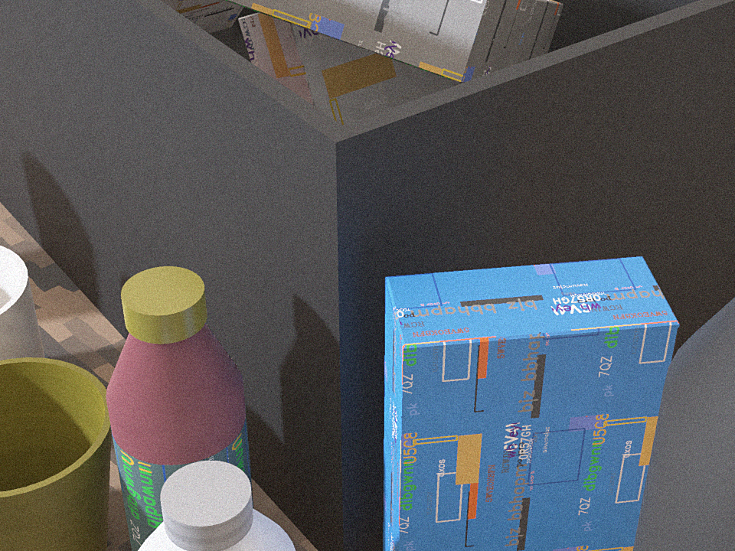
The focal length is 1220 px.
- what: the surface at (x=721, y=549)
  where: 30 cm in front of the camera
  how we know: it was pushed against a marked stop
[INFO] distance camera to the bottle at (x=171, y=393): 51 cm
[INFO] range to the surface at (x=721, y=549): 30 cm
